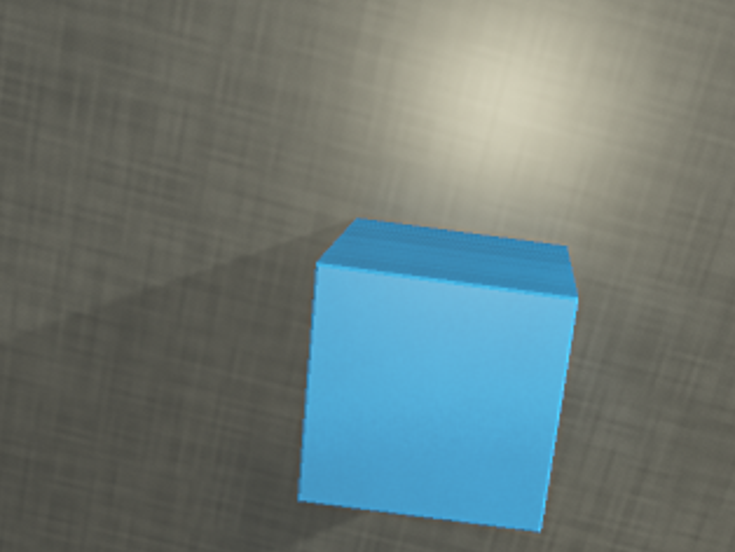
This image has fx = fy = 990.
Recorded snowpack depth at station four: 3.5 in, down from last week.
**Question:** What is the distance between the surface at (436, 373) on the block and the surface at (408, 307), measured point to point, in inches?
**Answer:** 0.5 in

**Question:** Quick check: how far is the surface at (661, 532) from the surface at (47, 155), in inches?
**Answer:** 6.6 in

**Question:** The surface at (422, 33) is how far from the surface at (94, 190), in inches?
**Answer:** 3.2 in

